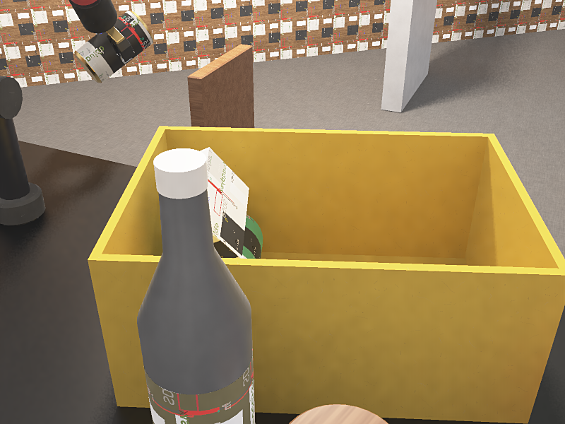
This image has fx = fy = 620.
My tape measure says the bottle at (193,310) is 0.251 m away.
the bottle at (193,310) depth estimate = 0.251 m
